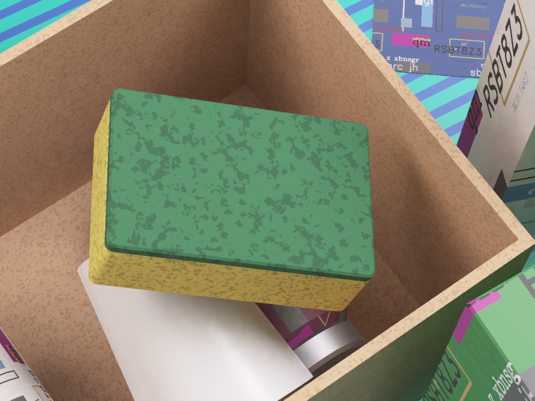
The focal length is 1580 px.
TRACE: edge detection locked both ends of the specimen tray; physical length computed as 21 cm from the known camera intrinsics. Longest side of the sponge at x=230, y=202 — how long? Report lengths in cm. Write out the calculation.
Depth ≈ 66.6 cm
Edges: (92, 184), (372, 216)
Size in pixels = √((372 - 92)² + (216 - 184)²) = 282 px
Actual size = depth · size in pixels / focal length = 66.6 · 282 / 1580 = 11.9 cm
